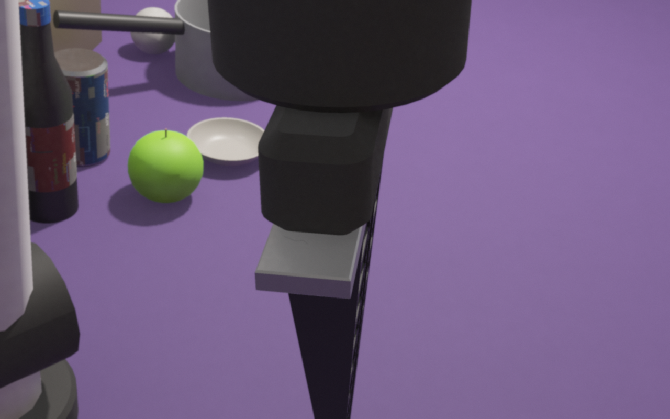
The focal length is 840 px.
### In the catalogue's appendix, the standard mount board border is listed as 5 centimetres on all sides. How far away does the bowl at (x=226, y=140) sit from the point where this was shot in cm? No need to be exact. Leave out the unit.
105

